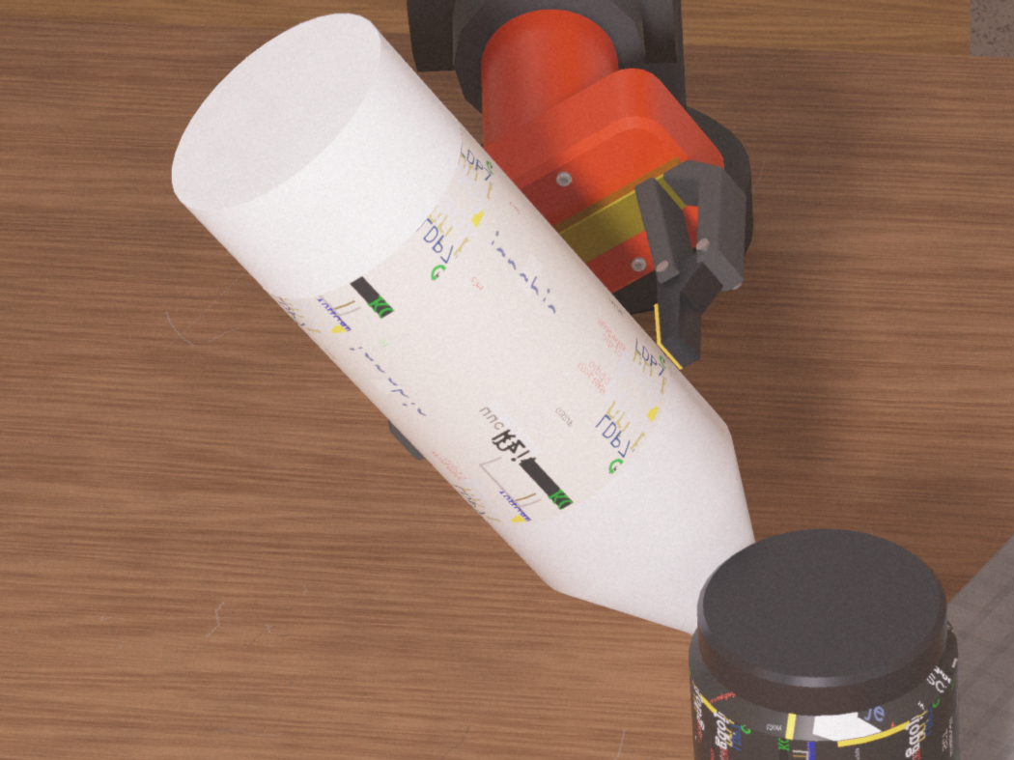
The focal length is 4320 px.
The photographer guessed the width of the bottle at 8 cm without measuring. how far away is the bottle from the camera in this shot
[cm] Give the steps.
True size ≈ 7.5 cm
Endpoints: (391, 420), (571, 249)
Size in pixels = √((571 - 391)² + (420 - 249)²) = 248 px
Depth = focal length × true size / size in pixels = 4320 × 7.5 / 248 = 130.6 cm
